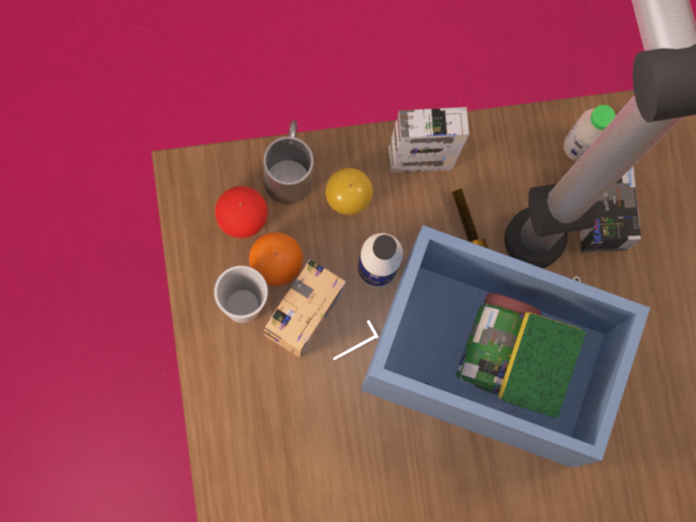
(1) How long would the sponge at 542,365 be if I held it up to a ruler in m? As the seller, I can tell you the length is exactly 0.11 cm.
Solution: I think there's been a mix-up: it looks like 0.11 m, not 0.11 cm.
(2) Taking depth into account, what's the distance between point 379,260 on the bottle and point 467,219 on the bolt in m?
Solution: 0.18 m
